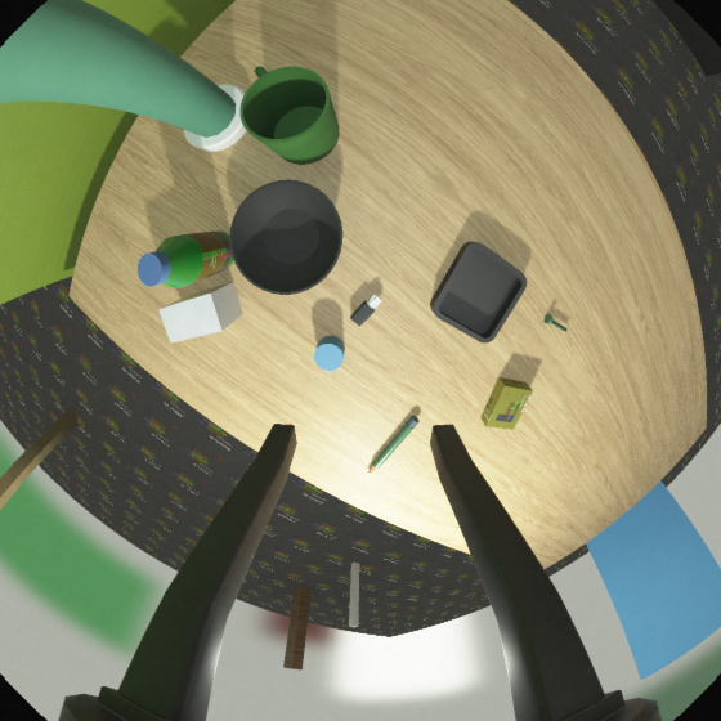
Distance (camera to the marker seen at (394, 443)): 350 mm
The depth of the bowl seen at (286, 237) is 257 mm.
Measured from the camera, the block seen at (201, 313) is 239 mm away.
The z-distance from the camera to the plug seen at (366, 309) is 279 mm.
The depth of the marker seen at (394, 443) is 350 mm.
